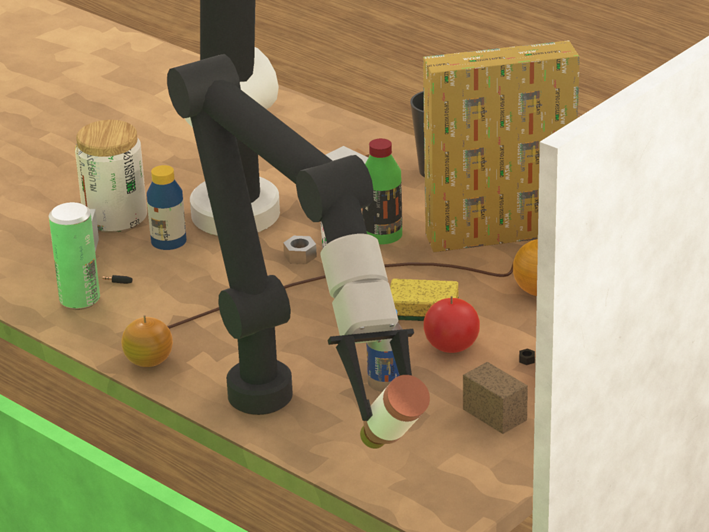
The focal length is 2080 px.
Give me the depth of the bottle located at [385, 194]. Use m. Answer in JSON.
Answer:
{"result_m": 2.76}
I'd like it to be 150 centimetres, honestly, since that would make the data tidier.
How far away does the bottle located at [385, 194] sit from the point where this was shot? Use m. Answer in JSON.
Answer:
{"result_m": 2.76}
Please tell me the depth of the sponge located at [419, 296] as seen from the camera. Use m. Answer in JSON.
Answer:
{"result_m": 2.63}
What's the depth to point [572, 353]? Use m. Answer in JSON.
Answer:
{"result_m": 2.02}
